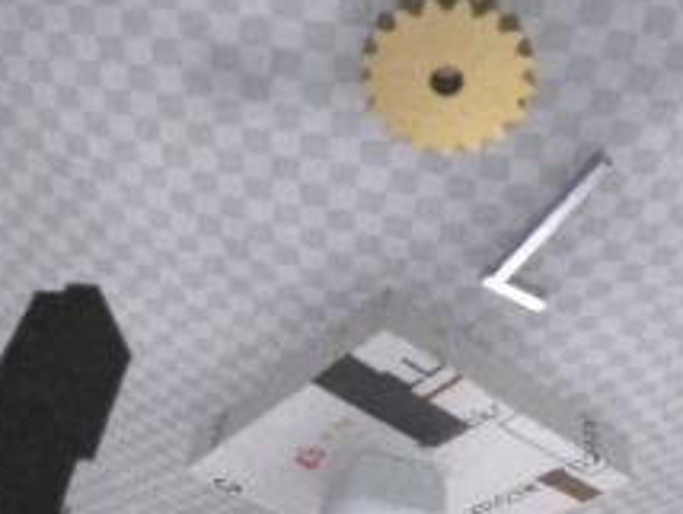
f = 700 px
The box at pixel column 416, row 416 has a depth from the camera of 26cm.
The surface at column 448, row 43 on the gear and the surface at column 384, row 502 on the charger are 17cm apart.
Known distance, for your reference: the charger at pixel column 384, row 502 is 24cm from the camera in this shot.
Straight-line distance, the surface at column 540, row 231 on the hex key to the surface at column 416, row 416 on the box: 8cm.
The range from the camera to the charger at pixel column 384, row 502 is 24cm.
